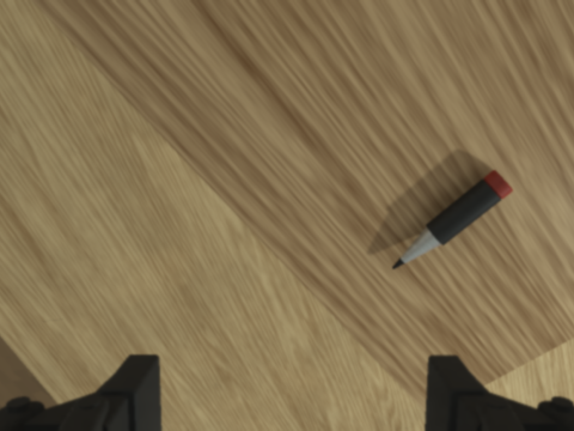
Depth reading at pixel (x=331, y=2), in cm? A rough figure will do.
28 cm
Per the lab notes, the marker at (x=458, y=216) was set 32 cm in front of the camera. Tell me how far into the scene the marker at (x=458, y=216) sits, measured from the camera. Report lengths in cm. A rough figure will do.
32 cm
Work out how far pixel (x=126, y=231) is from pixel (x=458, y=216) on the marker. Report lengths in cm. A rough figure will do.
22 cm
